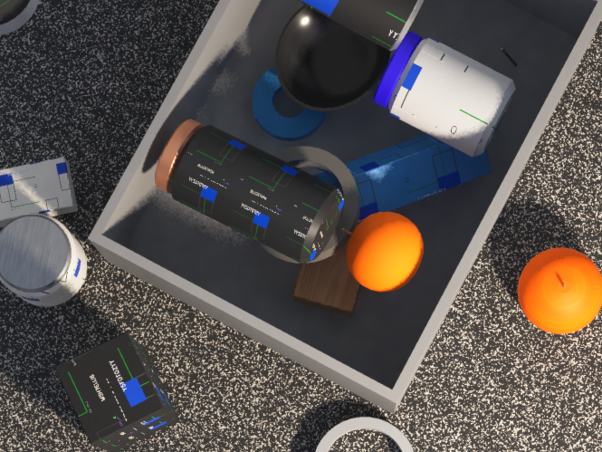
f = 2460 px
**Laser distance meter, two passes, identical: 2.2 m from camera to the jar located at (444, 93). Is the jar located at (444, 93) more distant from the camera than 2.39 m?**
no

